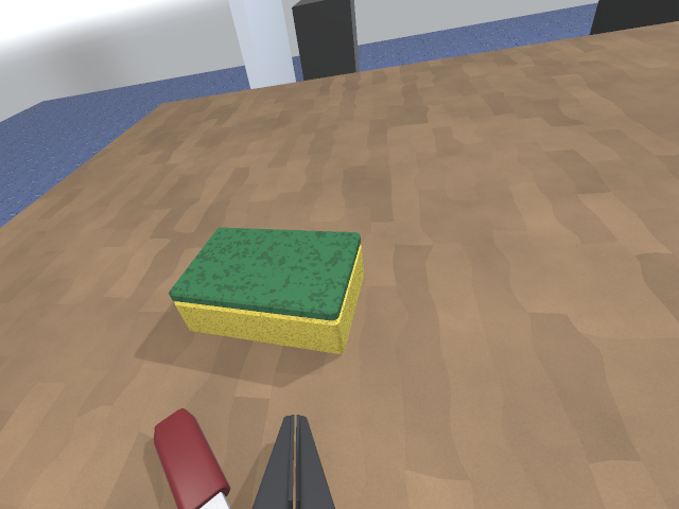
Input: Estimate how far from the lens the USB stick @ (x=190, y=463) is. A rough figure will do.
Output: 13 cm
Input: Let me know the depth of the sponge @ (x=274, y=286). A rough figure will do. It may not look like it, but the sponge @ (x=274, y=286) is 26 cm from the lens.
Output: 26 cm
